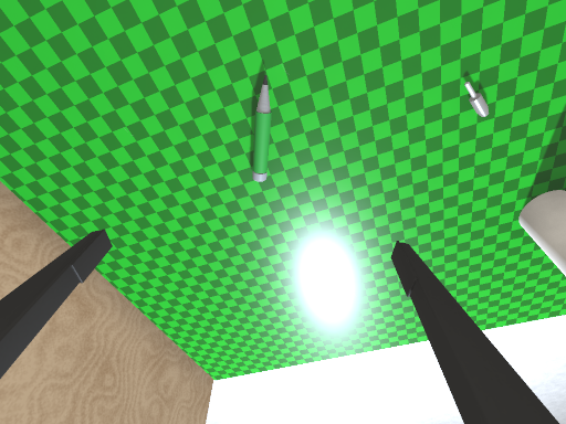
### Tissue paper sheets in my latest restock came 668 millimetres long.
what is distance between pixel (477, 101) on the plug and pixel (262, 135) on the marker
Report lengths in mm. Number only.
202

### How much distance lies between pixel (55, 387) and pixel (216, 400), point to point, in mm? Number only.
2353

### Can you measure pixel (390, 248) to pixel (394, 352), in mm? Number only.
1816

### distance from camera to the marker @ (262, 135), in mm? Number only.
262

